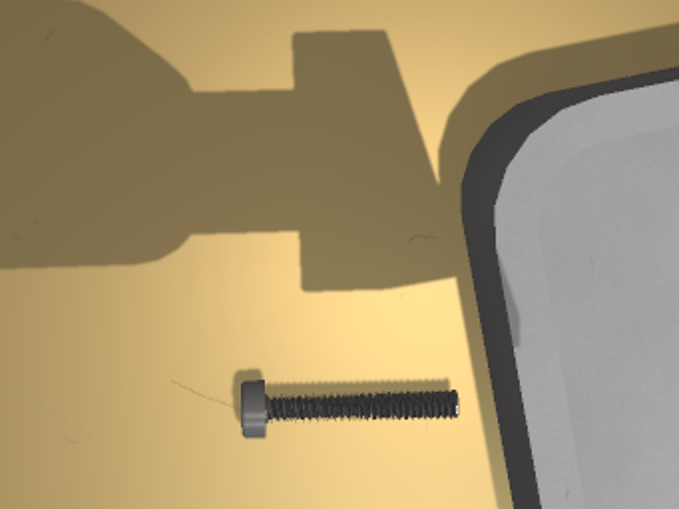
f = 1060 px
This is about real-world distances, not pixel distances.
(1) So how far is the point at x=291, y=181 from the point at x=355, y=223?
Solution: 1.5 cm
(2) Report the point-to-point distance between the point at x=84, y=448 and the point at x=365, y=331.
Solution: 6.3 cm
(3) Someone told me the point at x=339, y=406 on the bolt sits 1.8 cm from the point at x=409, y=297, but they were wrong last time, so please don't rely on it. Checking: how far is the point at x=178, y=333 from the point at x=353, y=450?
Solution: 4.4 cm
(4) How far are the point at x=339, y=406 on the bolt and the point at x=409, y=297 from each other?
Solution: 2.6 cm
